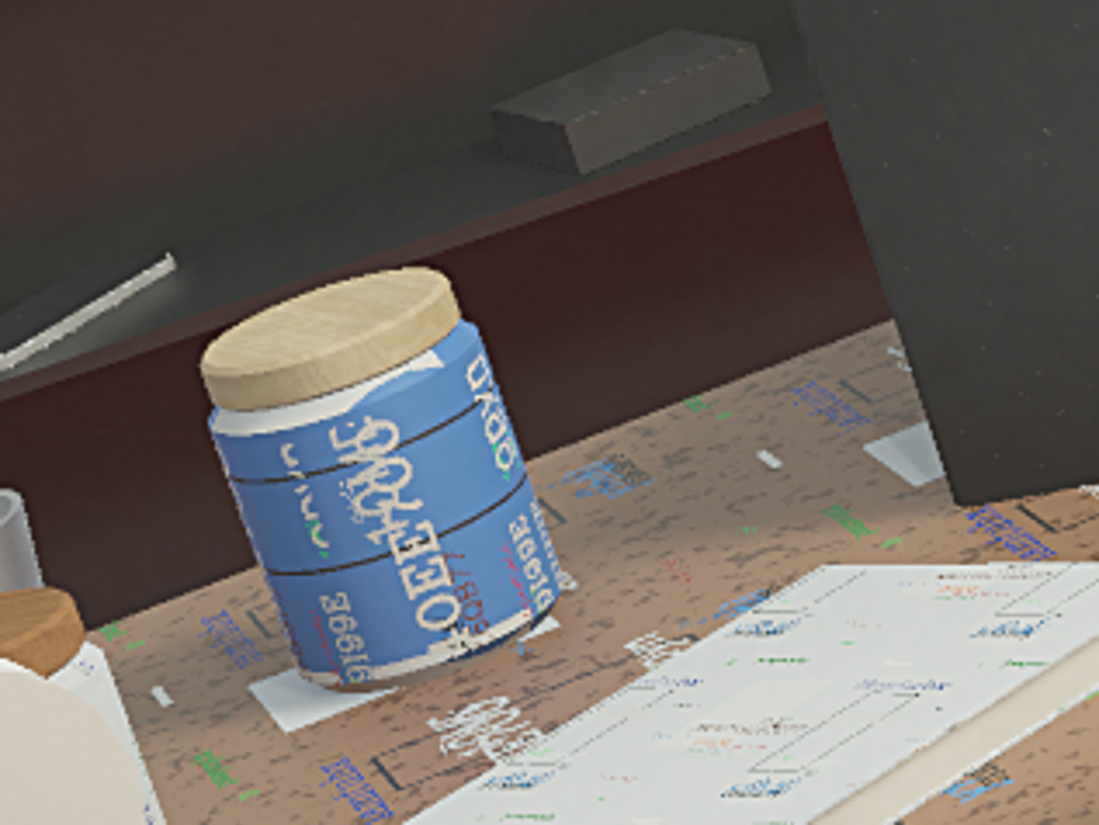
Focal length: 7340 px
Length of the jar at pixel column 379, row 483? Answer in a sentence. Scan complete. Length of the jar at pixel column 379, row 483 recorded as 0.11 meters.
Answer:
The longest visible dimension of the jar at pixel column 379, row 483 is 0.11 meters.
